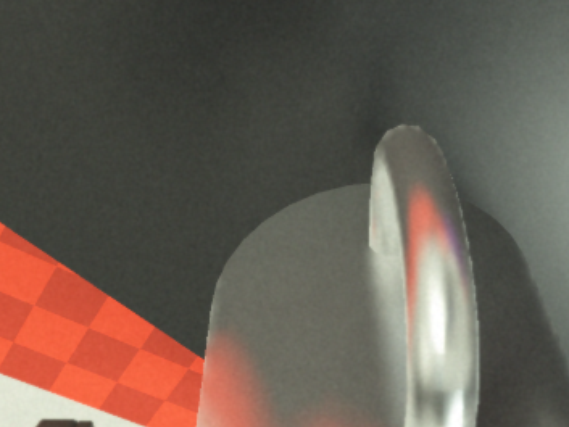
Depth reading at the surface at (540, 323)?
roughly 16.2 cm

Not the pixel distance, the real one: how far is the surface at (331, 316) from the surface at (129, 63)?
roughly 7 cm

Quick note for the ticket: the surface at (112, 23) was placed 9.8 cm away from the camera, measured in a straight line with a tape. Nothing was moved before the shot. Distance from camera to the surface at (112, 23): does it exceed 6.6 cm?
yes

